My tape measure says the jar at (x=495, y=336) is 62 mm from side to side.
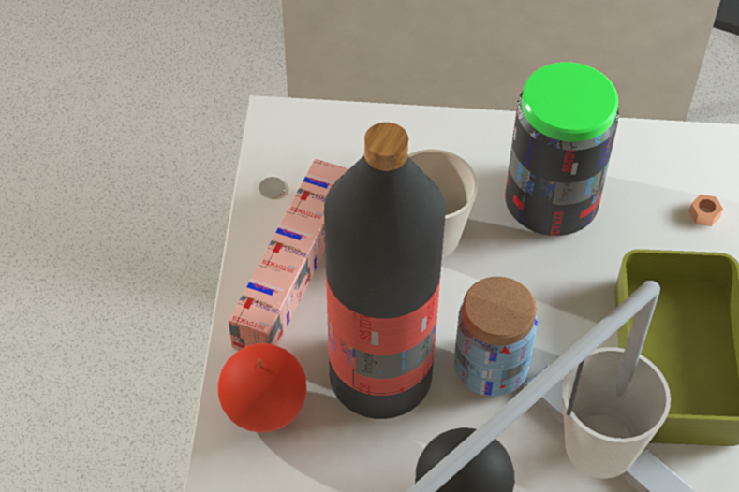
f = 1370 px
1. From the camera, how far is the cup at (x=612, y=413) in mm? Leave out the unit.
1083
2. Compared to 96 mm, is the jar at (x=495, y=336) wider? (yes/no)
No
